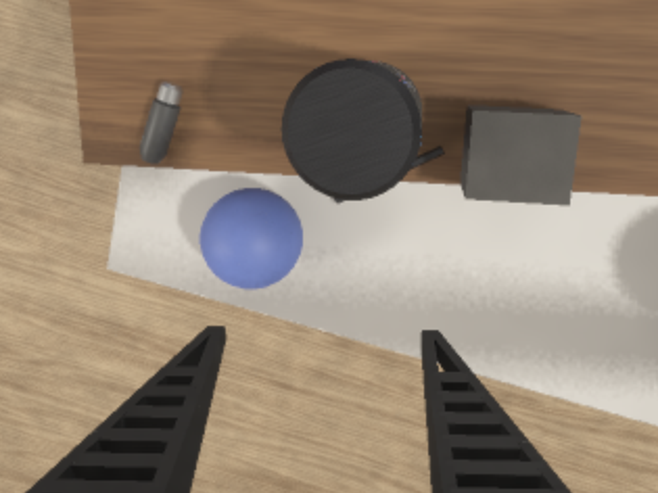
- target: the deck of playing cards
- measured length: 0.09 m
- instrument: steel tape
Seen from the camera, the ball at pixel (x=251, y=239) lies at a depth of 0.34 m.
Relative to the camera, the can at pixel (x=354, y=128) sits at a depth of 0.26 m.
